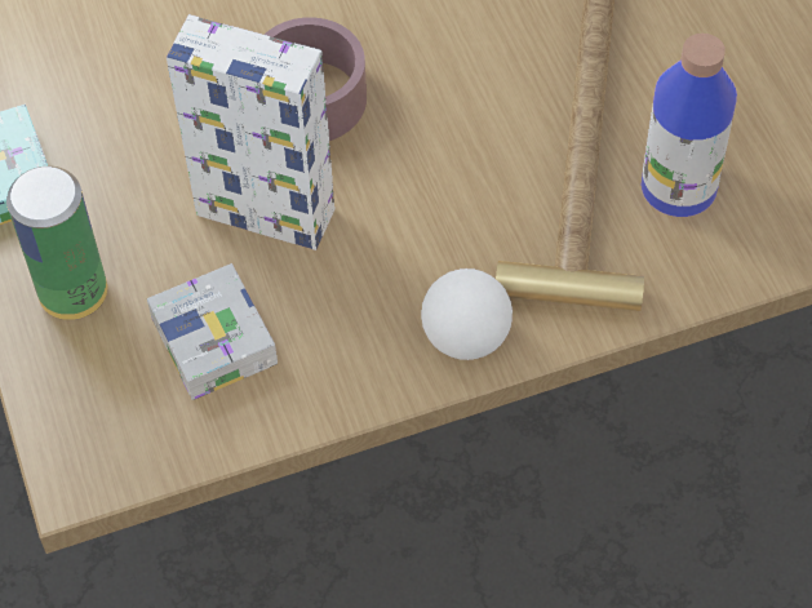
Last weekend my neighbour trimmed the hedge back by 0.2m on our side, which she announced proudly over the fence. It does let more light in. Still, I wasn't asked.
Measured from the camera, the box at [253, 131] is 1.4m away.
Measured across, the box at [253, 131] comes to 0.1m.
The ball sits 1.4m from the camera.
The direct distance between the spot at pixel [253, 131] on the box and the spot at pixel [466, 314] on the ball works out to 0.2m.
